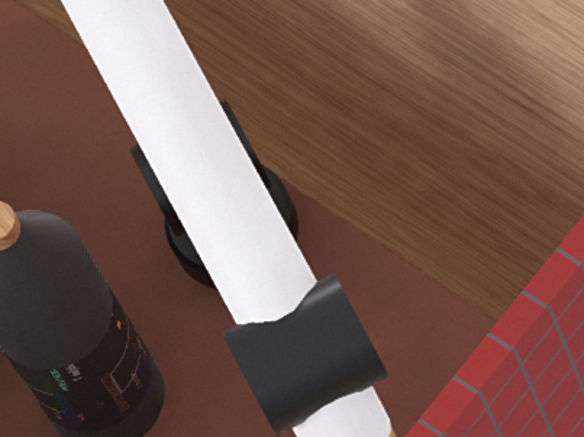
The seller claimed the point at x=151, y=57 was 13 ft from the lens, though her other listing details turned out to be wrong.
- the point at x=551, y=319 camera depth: 11 ft.
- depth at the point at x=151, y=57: 10 ft.
